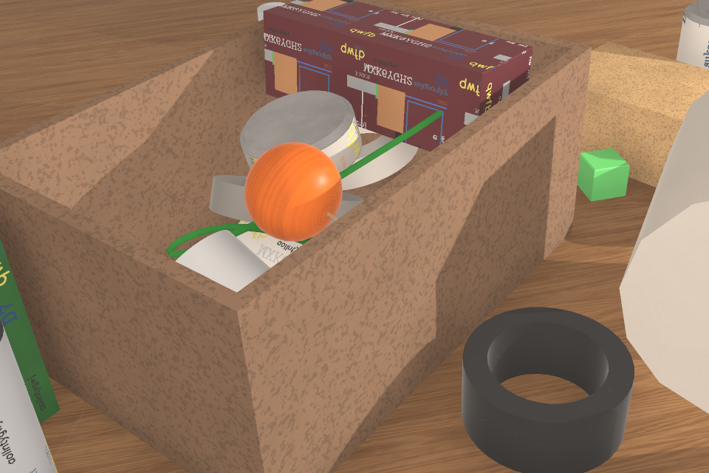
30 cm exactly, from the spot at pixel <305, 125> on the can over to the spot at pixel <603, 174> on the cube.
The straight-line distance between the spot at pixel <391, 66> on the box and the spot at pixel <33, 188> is 27 cm.
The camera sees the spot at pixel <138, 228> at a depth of 69 cm.
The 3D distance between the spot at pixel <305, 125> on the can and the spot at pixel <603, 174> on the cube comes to 30 cm.
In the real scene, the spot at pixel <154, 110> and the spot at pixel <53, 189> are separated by 10 cm, point to point.
